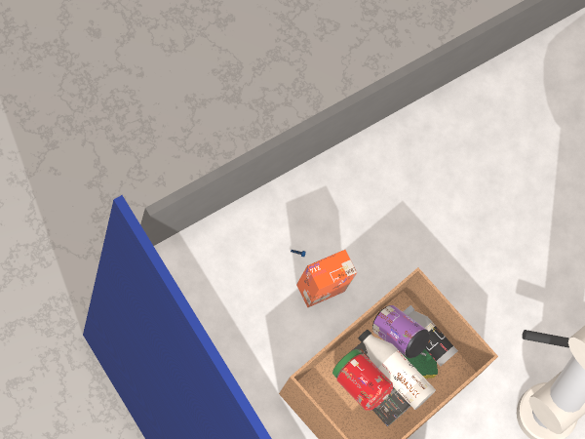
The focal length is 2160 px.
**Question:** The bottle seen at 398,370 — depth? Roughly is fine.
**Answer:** Somewhere near 4.6m.

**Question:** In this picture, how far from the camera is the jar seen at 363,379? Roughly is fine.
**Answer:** About 4.6m from the camera.

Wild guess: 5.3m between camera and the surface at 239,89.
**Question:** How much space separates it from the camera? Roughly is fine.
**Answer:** Somewhere near 5.6m.

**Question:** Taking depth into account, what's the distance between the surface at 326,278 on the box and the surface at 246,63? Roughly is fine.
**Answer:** That's roughly 1.1m.

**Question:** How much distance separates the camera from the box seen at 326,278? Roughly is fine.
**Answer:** 4.7m.

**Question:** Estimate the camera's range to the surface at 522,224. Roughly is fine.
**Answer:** Looks like 5m.

